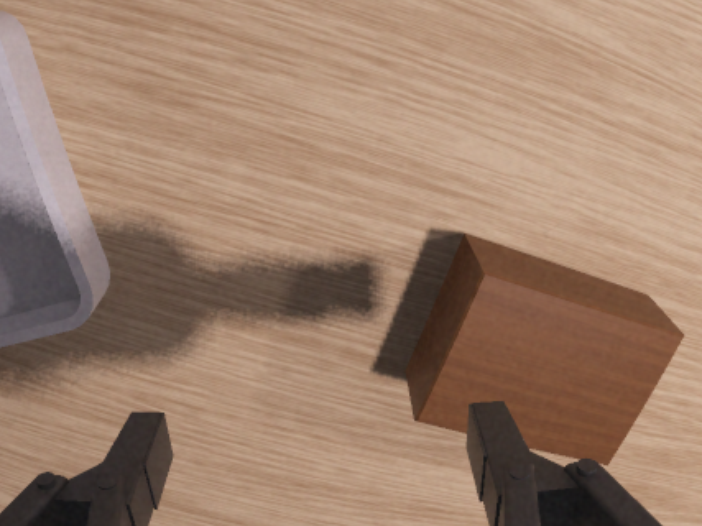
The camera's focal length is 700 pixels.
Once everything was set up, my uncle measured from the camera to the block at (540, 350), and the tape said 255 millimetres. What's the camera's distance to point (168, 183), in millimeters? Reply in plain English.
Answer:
In camera coordinates, point (168, 183) has a depth of 267 millimetres.
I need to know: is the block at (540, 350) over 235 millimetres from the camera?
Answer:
yep
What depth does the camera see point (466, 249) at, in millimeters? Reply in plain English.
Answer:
The z-distance from the camera to point (466, 249) is 269 millimetres.
